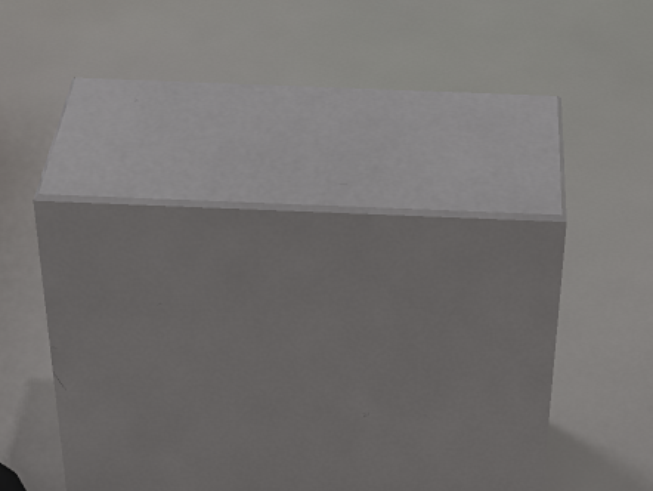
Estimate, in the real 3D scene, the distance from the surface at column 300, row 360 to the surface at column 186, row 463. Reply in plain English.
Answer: Close to 3 cm.
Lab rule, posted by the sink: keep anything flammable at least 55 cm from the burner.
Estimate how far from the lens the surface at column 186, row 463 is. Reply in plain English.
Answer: Depth: 36 cm.
